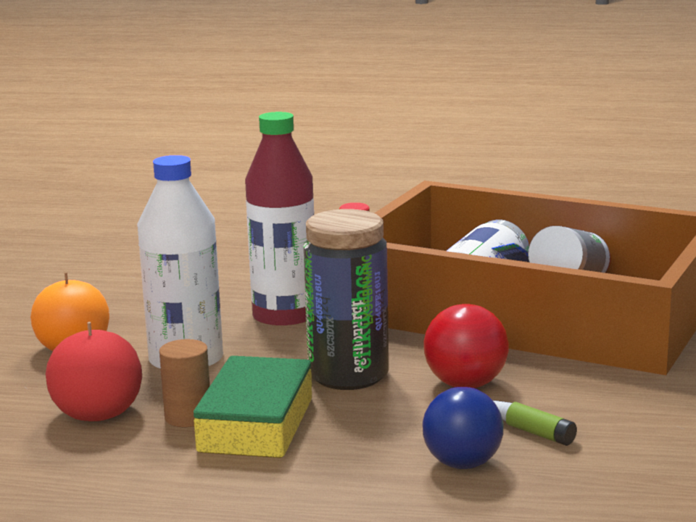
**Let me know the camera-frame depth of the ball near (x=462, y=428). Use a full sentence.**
Along the camera's viewing axis, the ball near (x=462, y=428) is 907 millimeters out.

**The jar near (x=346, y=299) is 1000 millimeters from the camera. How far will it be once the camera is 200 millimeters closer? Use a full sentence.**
It works out to 800 millimeters.

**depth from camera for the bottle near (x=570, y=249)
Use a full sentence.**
The bottle near (x=570, y=249) has a depth from the camera of 1101 millimeters.

